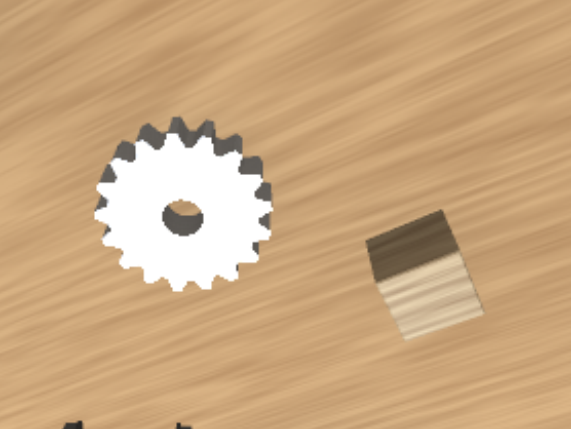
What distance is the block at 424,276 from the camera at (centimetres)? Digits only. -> 20.6
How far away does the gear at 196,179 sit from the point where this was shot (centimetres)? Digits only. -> 20.2
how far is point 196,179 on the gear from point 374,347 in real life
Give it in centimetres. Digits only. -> 9.7
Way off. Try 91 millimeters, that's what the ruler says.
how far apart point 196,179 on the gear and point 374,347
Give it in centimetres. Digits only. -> 9.1
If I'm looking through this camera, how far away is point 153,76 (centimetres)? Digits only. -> 18.8
